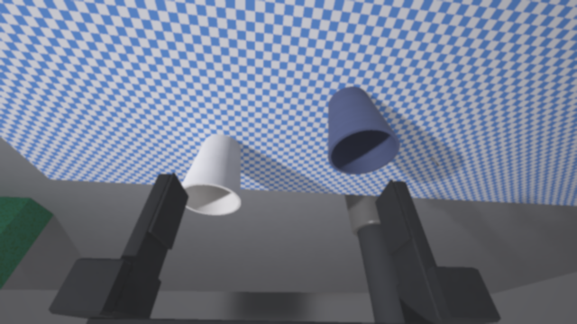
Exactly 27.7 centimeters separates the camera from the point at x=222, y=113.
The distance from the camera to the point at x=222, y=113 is 27.7 centimeters.
